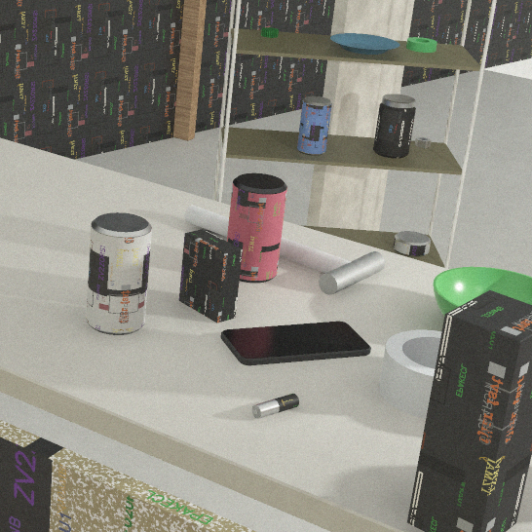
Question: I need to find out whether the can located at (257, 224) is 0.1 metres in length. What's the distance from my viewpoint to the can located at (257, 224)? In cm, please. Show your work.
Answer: Physical size: about 13.2 cm
Opposite edges: (249, 282), (261, 174)
Size in pixels = sqrt((261 - 249)^2 + (282 - 174)^2) = 109 px
Focal length: about 1260 px
Depth = focal length * physical size / size in pixels = 1260 * 13.2 / 109 = 152.6 cm
